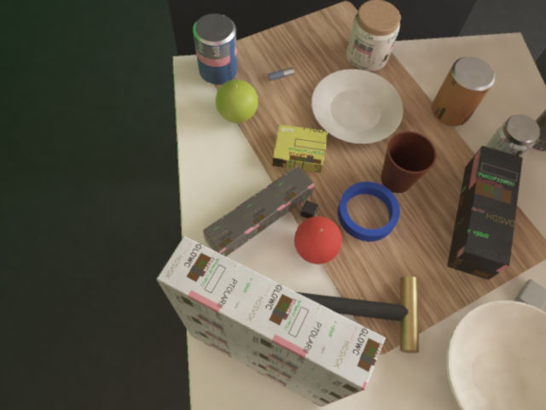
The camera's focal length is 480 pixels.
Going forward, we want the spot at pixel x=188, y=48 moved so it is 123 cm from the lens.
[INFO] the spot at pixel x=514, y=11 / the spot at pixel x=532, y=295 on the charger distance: 209 cm
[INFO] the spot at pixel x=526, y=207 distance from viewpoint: 82 cm
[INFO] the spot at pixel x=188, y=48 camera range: 120 cm
